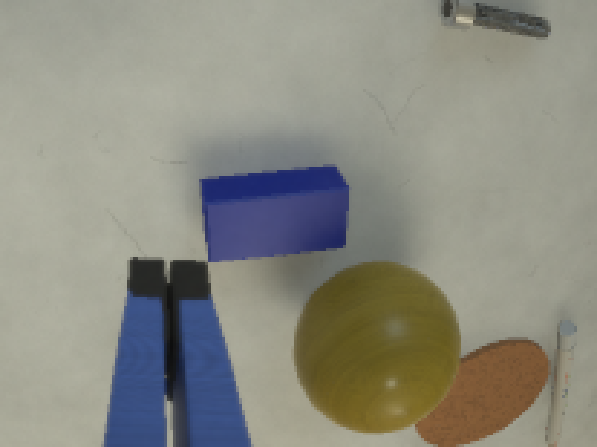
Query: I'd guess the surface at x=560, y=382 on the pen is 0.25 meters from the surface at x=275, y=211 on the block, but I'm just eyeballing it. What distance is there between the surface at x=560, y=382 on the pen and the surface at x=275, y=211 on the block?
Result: 0.227 meters
